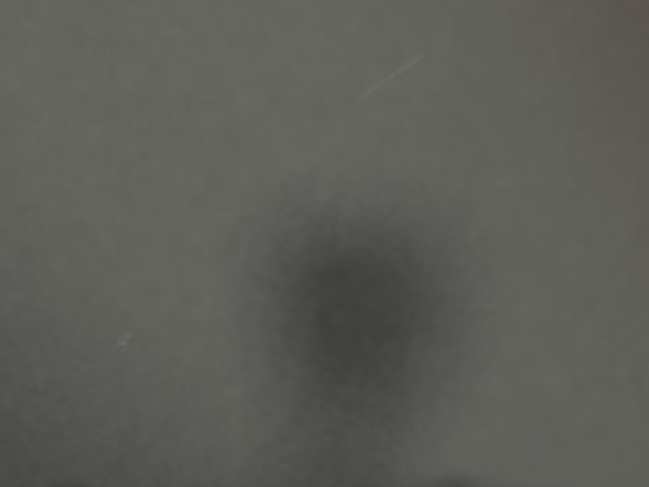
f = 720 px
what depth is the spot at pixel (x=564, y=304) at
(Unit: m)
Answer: 0.152 m.
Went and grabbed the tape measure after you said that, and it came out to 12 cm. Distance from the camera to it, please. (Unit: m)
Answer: 0.12 m.
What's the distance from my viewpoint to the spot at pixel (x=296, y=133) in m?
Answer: 0.114 m.
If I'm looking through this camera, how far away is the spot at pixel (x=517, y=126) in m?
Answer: 0.116 m.
